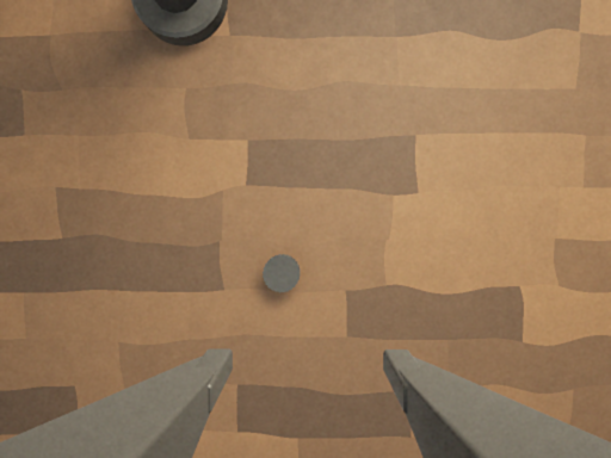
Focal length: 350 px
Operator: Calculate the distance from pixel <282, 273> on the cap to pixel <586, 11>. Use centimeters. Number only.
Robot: 39.7
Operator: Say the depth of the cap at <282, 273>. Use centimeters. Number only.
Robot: 34.5
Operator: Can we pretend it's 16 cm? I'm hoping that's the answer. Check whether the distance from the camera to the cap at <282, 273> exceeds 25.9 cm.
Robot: yes
